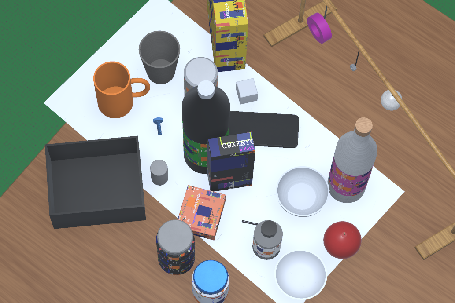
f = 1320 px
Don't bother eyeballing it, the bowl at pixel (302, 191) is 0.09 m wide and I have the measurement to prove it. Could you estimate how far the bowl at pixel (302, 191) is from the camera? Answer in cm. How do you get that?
Actual size = 9.0 cm (your figure)
Edges: (275, 191), (329, 191)
Apparent size = 329 - 275 = 54 px
Distance = focal length * actual size / apparent size = 1320 * 9.0 / 54 = 220.0 cm
